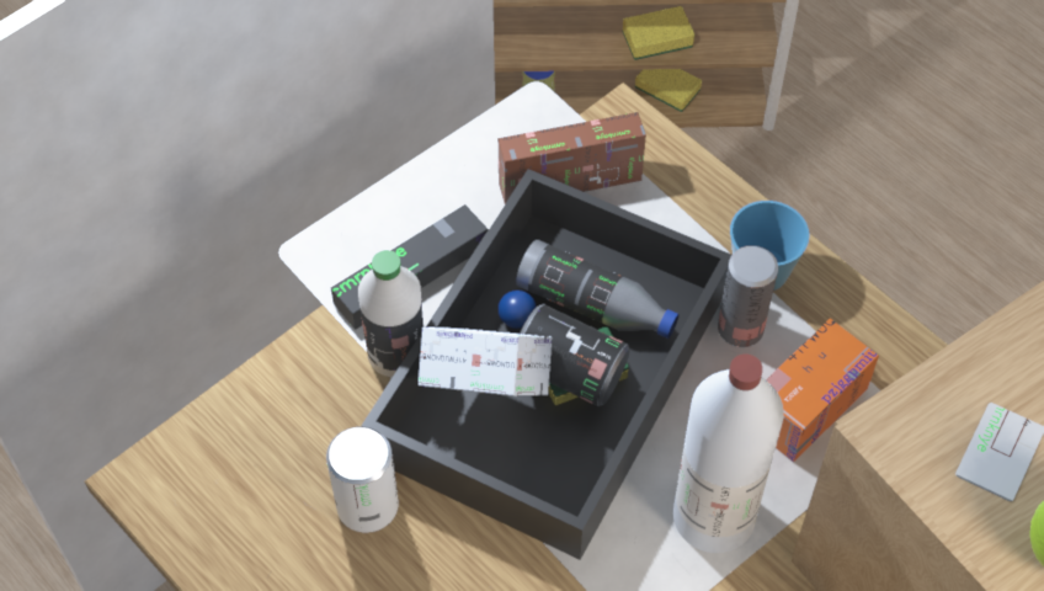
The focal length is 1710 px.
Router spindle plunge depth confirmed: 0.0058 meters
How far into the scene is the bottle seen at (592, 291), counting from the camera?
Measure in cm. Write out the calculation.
Physical size ≈ 18.8 cm
Opposite edges: (522, 260), (674, 327)
Size in the image = √((674 - 522)² + (327 - 260)²) = 166 px
Depth = focal length × physical size / size in the image = 1710 × 18.8 / 166 = 193.7 cm
